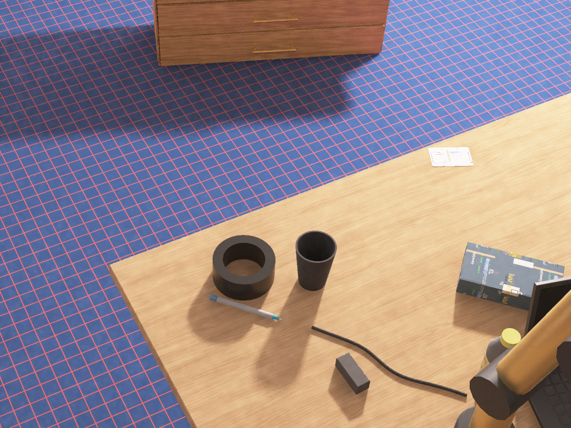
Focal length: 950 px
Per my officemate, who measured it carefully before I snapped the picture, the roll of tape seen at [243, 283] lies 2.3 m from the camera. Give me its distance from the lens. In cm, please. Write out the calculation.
Depth = 230.0 cm (given)
So the depth is 230.0 cm.
